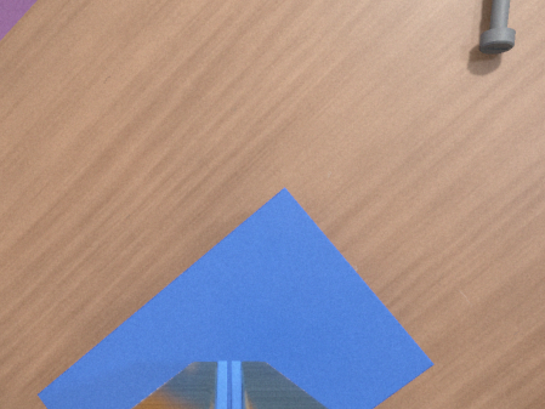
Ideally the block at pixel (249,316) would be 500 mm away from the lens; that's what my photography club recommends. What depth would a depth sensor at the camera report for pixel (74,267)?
It's roughly 160 mm from the lens.

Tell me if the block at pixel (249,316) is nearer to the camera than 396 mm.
Yes.

